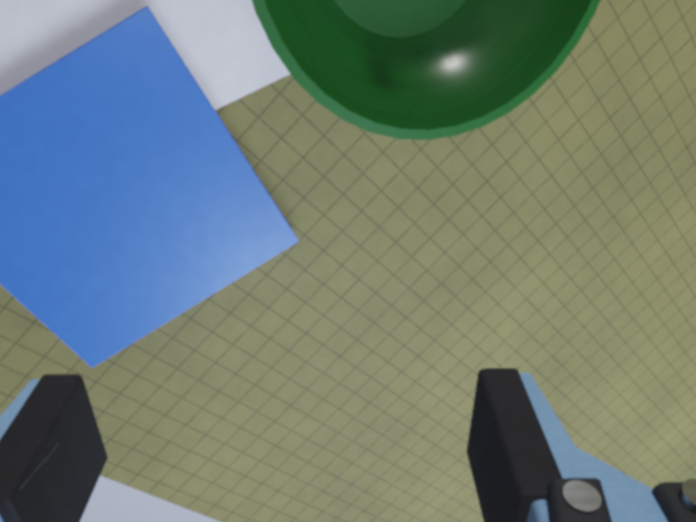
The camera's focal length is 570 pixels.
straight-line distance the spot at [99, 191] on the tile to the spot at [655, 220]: 22.7 centimetres
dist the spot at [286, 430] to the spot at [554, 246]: 14 centimetres
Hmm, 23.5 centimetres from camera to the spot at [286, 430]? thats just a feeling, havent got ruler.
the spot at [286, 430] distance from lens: 24.6 centimetres
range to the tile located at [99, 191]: 17 centimetres
